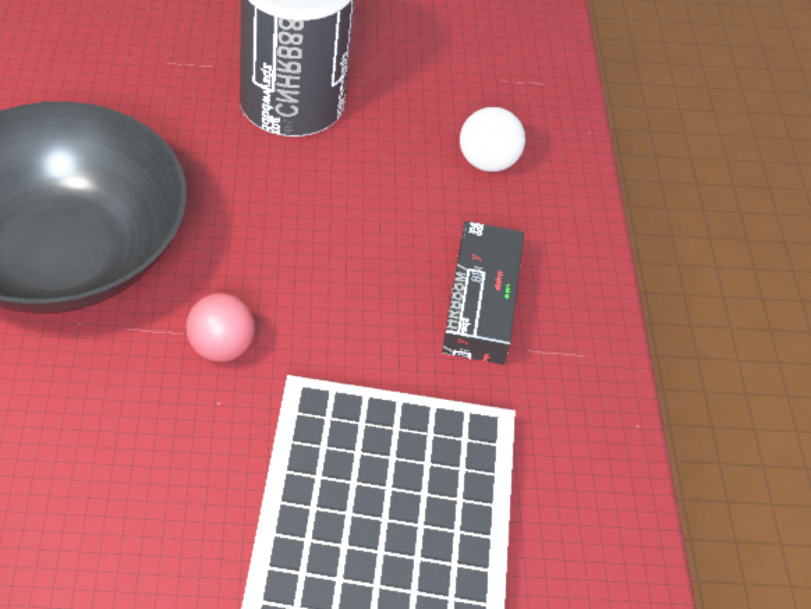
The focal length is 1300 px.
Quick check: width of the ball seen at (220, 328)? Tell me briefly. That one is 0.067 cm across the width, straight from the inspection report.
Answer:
0.067 cm can't be right. It looks like about 3.8 cm.
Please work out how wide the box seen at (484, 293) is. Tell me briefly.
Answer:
roughly 3.6 cm
